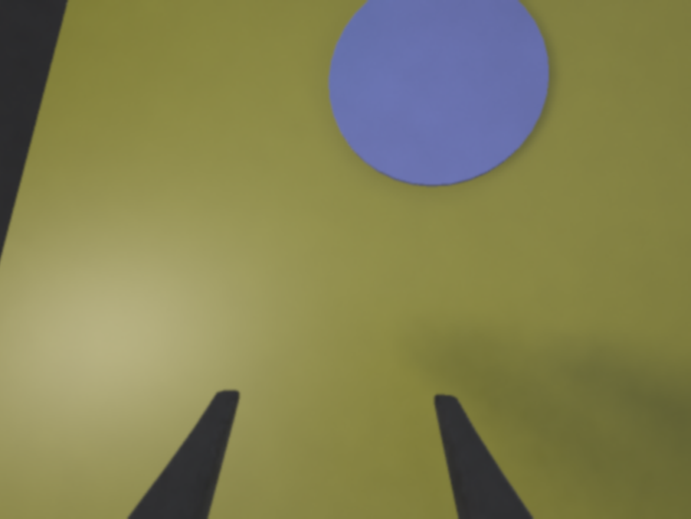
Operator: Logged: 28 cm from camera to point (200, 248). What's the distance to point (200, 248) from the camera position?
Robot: 28 cm
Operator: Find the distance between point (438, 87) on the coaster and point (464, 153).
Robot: roughly 4 cm
